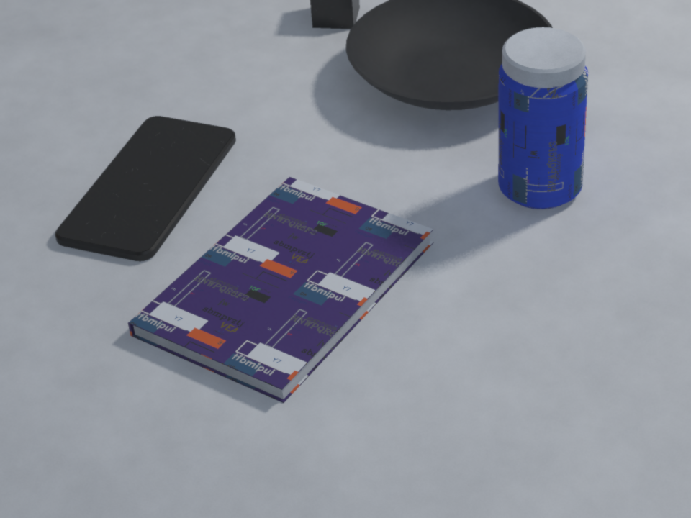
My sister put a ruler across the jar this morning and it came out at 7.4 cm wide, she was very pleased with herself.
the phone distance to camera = 135 cm
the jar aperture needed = 7.4 cm
